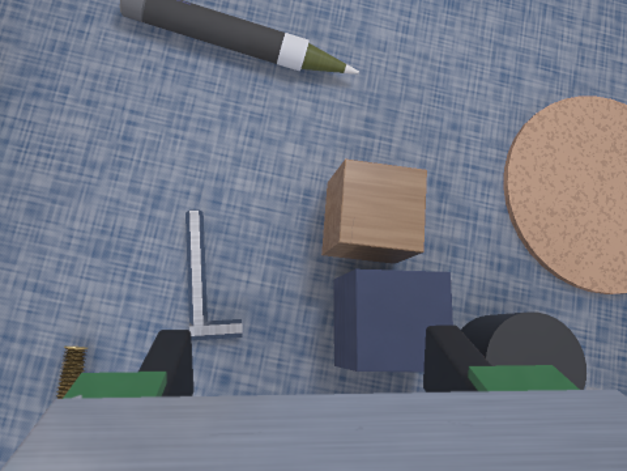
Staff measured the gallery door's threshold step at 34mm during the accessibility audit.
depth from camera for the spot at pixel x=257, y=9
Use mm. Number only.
267
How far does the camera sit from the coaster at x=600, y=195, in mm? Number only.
279
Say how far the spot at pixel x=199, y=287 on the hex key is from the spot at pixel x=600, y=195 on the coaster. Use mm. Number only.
205
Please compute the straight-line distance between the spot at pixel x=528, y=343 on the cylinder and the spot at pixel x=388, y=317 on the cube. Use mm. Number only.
63
